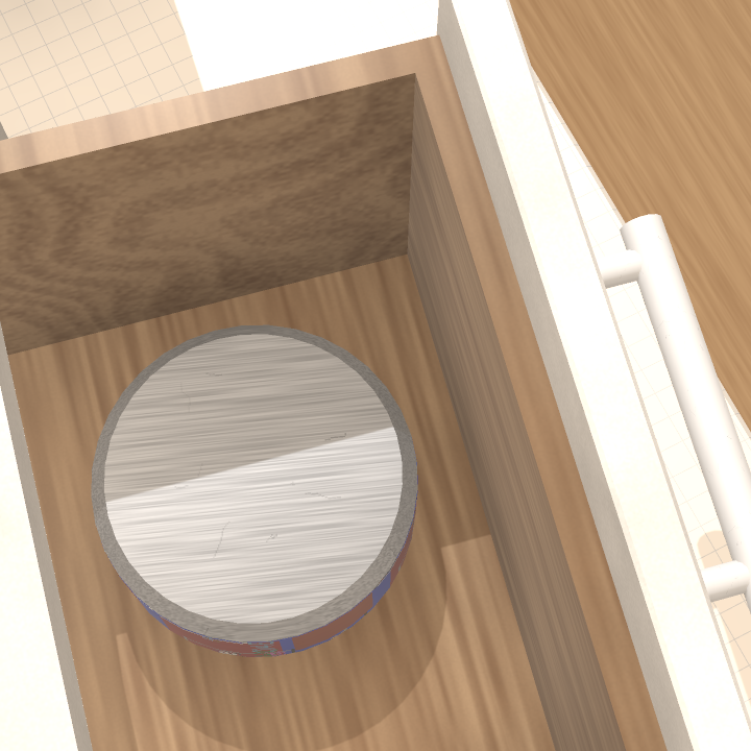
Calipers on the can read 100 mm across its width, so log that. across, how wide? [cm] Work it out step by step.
Actual size = 10.0 cm (from the question)
So the width is 10.0 cm.
